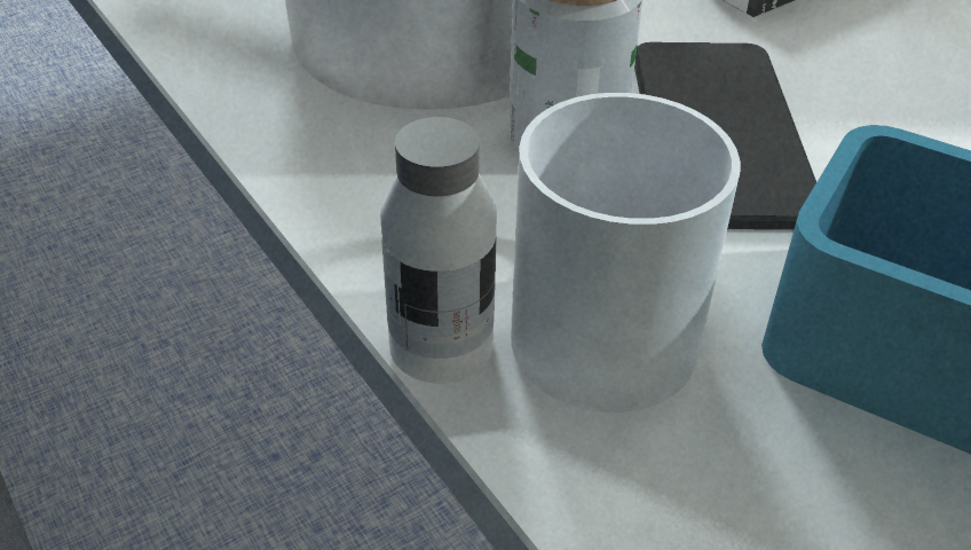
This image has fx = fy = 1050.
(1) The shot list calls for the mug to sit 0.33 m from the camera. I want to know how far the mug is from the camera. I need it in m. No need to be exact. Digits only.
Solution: 0.37
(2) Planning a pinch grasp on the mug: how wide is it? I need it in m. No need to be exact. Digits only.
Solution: 0.08
